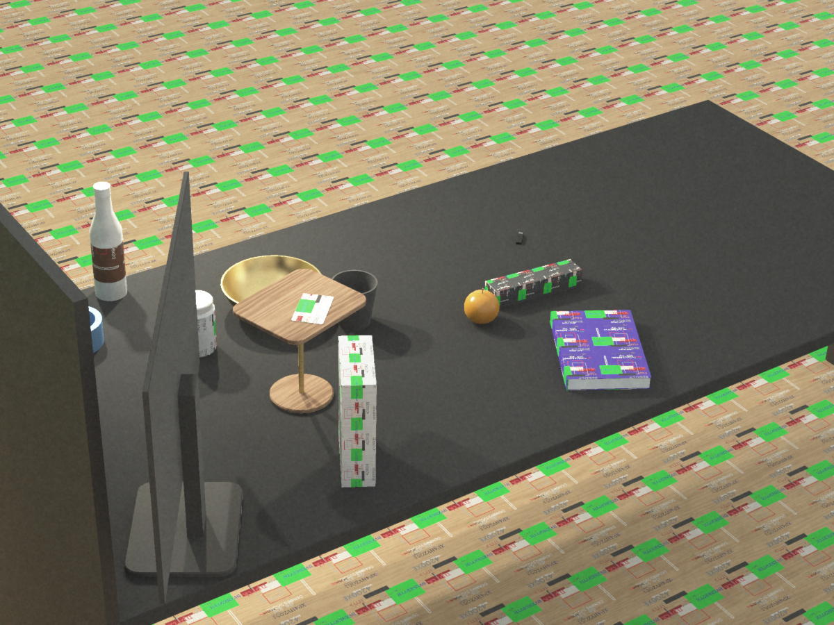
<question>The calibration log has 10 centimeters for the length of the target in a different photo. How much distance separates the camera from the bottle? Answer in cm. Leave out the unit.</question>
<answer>315</answer>
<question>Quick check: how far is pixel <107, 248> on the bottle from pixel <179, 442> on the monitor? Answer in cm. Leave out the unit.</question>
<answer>72</answer>
